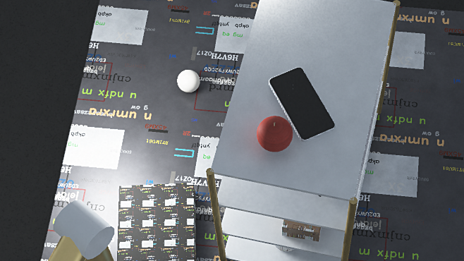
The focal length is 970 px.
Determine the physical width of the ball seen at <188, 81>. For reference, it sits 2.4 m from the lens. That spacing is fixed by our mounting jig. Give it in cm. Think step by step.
Distance: about 240.0 cm (from the question)
Edges: (177, 81), (199, 81)
Size in pixels = 199 - 177 = 22 px
Physical size = distance * size in pixels / focal length = 240.0 * 22 / 970 = 5.4 cm
